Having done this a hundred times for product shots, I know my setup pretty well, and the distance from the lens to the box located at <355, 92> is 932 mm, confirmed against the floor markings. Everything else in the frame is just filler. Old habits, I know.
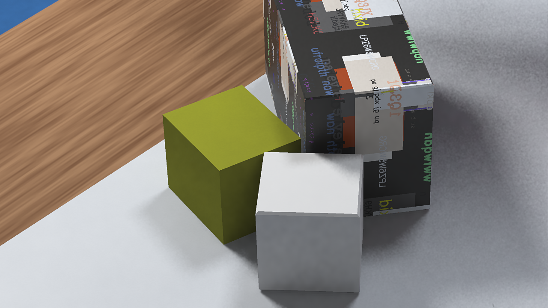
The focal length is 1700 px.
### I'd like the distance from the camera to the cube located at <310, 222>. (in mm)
Approx. 904 mm.

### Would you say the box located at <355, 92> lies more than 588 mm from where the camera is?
Yes.

